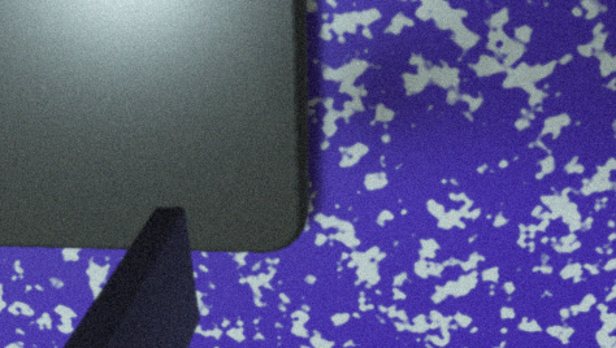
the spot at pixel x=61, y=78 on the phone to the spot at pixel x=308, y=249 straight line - 63 millimetres.
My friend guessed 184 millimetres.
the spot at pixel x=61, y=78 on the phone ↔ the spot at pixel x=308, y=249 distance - 63 millimetres.
